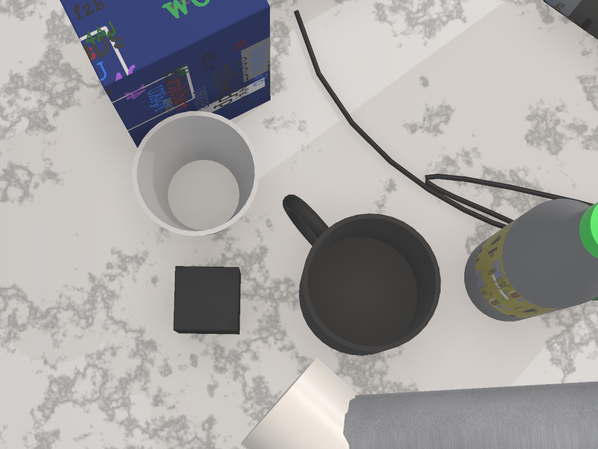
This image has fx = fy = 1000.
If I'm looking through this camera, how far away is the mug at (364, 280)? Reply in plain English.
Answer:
The distance from the camera to the mug at (364, 280) is 69.2 cm.
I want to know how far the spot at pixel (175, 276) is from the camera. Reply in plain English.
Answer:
The spot at pixel (175, 276) sits 65.2 cm from the camera.
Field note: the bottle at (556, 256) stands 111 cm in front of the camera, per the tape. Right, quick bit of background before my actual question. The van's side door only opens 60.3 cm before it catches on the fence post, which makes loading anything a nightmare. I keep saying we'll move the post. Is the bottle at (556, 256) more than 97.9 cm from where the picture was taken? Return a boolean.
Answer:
True
